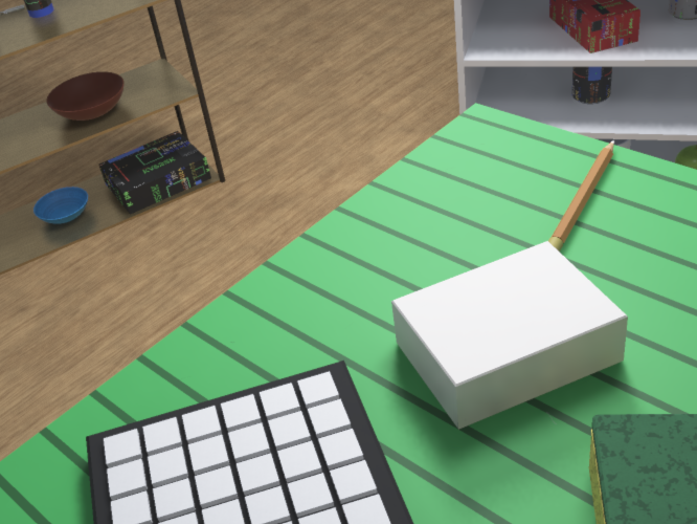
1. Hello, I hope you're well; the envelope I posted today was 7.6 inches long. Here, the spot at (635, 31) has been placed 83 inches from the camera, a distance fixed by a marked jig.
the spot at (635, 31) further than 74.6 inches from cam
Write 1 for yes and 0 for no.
1
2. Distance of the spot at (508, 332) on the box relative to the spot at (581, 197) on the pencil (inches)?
6.9 inches
